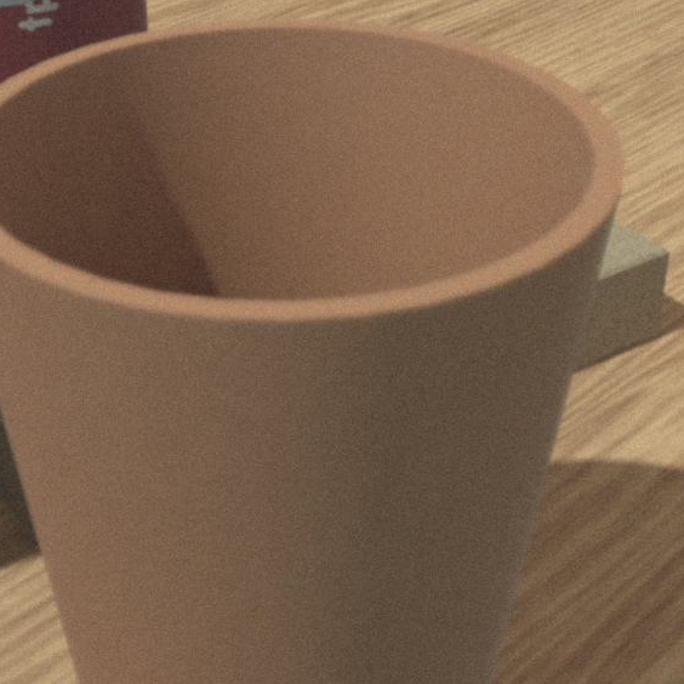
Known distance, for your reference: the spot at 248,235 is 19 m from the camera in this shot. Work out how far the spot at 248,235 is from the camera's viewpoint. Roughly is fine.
19 m can't be right. It looks like about 19 cm.
